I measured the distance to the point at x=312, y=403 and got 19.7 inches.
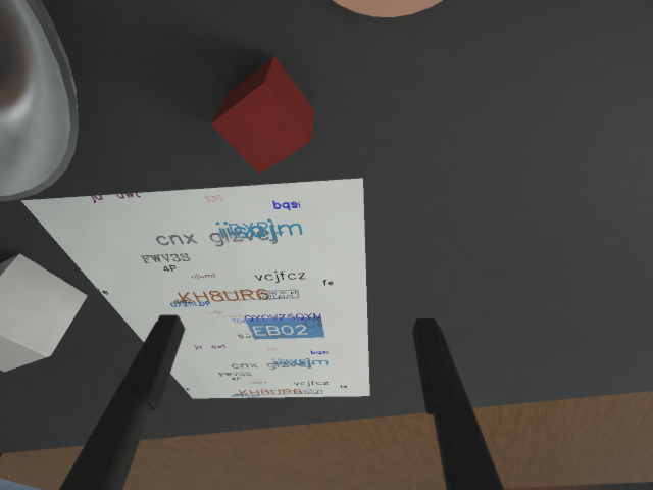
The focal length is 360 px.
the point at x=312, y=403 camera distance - 19.7 inches
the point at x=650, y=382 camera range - 16.9 inches
